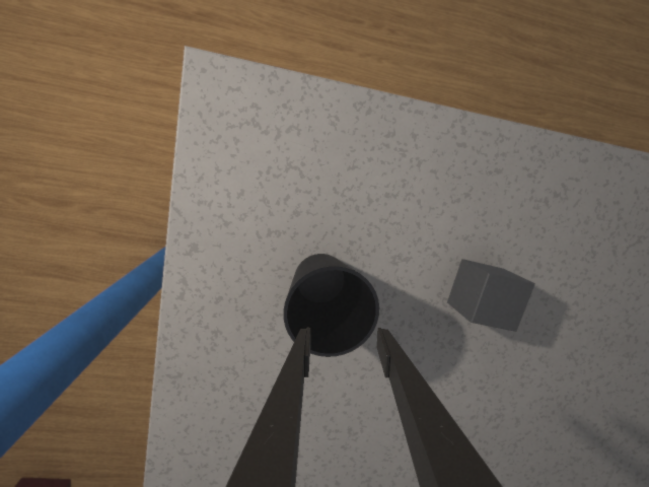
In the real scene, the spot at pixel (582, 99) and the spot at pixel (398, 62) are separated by 70 centimeters, point to point.
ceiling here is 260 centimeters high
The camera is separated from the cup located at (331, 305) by 34.9 centimeters.
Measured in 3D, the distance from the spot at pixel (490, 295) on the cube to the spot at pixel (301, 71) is 102.1 centimeters.
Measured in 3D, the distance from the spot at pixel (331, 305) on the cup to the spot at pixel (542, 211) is 24.5 centimeters.
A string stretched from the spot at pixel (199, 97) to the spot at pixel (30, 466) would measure 171.1 centimeters.
